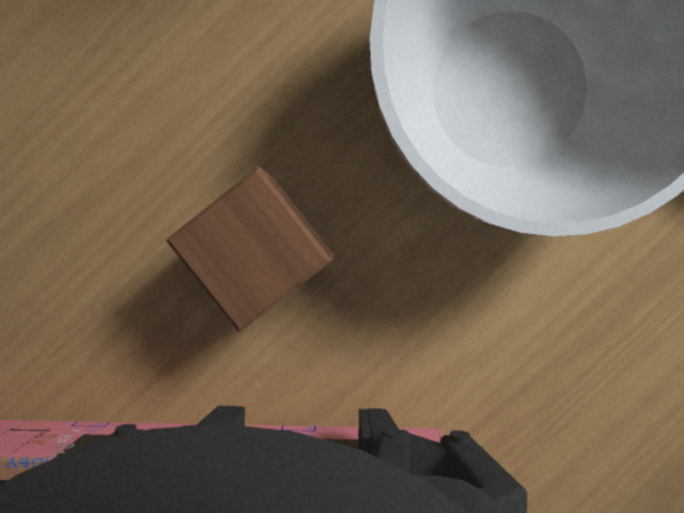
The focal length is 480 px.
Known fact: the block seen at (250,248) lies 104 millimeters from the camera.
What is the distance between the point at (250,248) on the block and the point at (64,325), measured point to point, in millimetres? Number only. 66
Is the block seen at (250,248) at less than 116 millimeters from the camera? yes
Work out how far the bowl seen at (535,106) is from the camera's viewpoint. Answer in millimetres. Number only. 125
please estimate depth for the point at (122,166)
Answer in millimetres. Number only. 129
